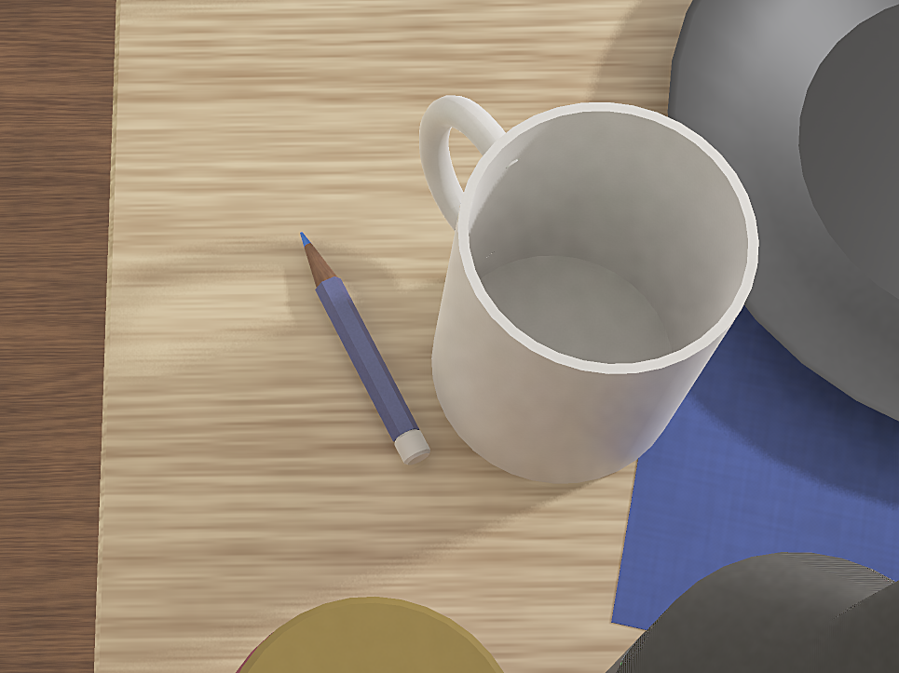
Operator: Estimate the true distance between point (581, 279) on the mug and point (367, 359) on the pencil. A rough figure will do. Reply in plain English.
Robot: 8 centimeters
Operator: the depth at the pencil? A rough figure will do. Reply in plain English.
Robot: About 56 centimeters from the camera.
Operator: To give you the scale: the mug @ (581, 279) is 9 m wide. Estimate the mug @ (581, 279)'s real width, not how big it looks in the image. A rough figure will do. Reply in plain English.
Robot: I think there's been a mix-up: it looks like 9 centimeters, not 9 m.
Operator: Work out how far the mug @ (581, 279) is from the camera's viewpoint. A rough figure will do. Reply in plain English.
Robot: 57 centimeters from the camera.
